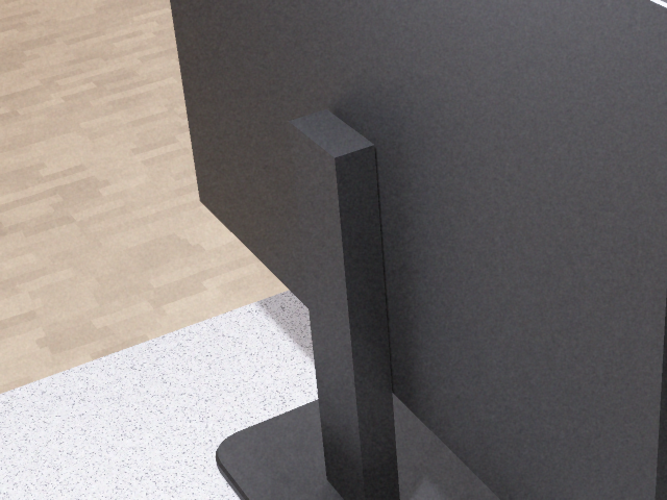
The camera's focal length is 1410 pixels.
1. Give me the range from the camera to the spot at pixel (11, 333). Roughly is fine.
268 centimeters
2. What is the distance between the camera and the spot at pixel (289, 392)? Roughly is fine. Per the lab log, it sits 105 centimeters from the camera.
105 centimeters
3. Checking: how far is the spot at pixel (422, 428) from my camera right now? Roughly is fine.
99 centimeters
